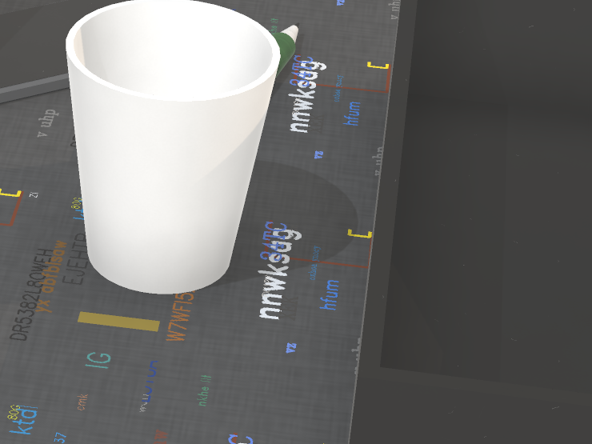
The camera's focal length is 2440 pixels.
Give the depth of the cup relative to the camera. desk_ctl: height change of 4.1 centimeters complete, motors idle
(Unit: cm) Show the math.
Real span ≈ 7.4 cm
Endpoints: (73, 122), (253, 166)
Span in pixels = sqrt((253 - 73)^2 + (166 - 122)^2) = 185 px
Depth = focal length * real span / span in pixels = 2440 * 7.4 / 185 = 97.6 cm
